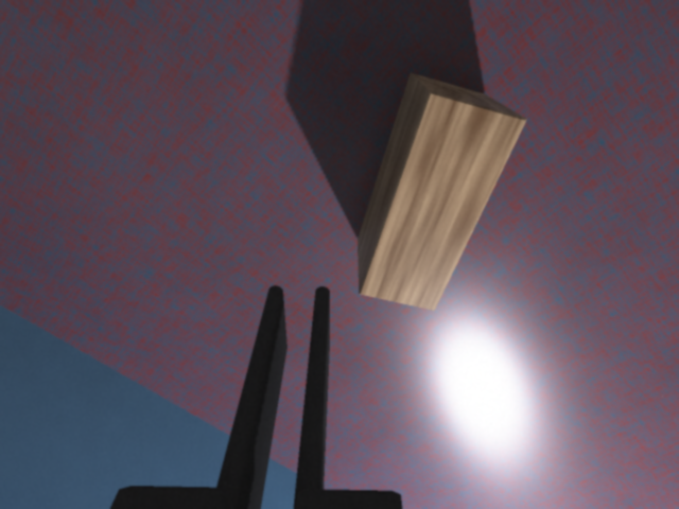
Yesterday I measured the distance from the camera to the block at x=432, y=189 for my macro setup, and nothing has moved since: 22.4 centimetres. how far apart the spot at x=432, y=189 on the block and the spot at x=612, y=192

17.2 centimetres

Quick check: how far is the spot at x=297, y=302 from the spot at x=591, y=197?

25.2 centimetres

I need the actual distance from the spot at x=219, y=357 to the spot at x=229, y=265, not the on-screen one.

11.3 centimetres

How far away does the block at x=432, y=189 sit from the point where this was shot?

22.4 centimetres

